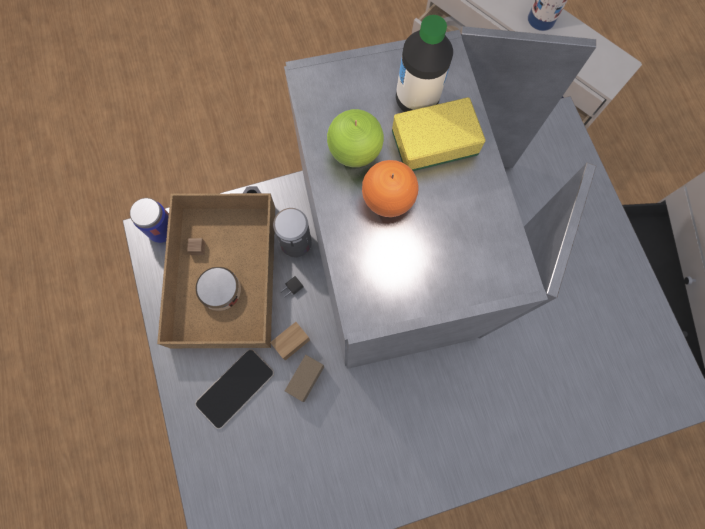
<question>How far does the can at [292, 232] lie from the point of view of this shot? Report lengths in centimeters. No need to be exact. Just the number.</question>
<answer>99</answer>
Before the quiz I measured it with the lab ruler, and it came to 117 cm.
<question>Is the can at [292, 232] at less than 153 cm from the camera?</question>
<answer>Yes.</answer>
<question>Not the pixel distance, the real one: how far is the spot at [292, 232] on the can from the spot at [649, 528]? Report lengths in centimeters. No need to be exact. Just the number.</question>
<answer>194</answer>
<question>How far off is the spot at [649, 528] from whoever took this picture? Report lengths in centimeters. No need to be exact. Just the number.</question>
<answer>208</answer>
